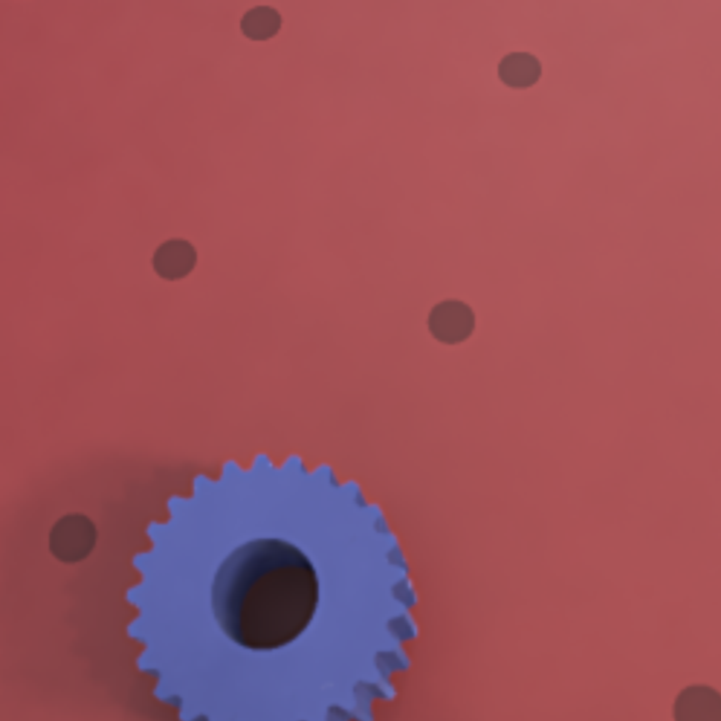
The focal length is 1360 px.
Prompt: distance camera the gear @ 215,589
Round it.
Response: About 17 cm

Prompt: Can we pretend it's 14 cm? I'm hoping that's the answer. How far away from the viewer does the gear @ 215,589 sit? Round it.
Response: About 17 cm

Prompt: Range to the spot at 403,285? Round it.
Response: About 20 cm

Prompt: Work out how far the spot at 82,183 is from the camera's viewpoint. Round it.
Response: About 21 cm

